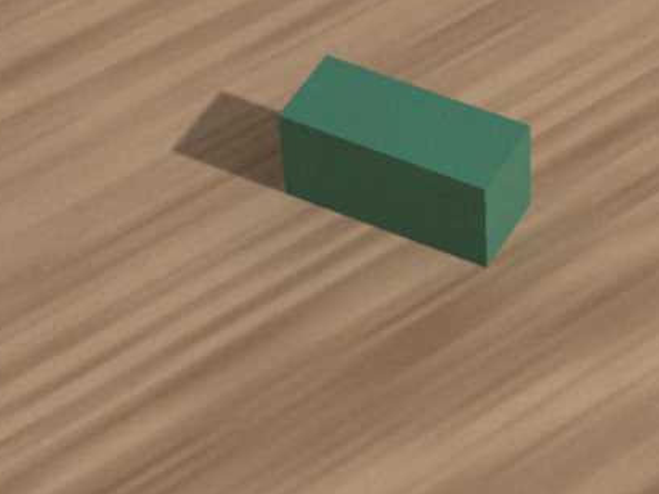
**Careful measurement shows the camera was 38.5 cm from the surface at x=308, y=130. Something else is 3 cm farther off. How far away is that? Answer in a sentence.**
That would be 41.5 cm.

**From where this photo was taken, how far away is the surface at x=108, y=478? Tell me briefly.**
Depth: 36.4 cm.

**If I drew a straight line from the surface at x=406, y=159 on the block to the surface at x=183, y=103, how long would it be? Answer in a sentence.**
I get 4.9 cm.

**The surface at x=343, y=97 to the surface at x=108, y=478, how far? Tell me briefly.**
Straight line: 6.7 cm.

